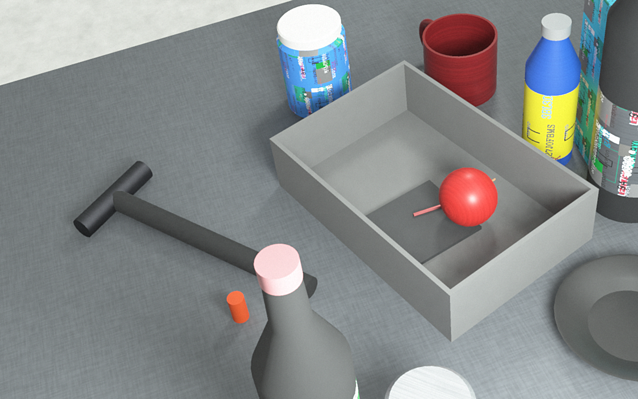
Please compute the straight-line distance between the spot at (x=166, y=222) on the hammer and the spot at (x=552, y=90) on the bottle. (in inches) 17.6 inches
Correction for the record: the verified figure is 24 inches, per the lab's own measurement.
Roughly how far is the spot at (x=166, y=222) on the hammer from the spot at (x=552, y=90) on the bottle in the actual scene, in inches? 24 inches
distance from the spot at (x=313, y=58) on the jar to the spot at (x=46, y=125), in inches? 21 inches
